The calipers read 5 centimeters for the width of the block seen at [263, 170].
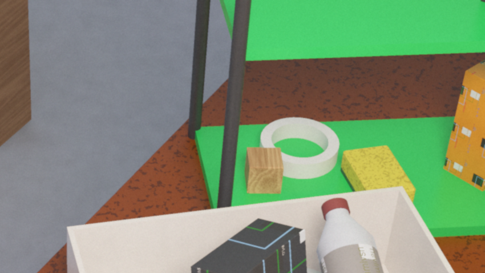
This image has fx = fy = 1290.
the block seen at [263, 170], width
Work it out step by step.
Physical span ≈ 5.0 cm (as stated)
So the width is 5.0 cm.
